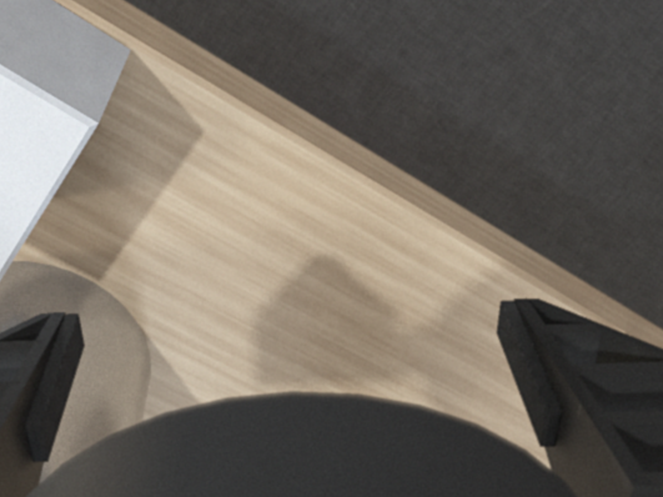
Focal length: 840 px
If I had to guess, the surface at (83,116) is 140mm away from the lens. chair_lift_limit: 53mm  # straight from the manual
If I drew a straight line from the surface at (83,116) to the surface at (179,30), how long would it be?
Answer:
~740mm.
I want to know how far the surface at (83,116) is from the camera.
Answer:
~183mm.
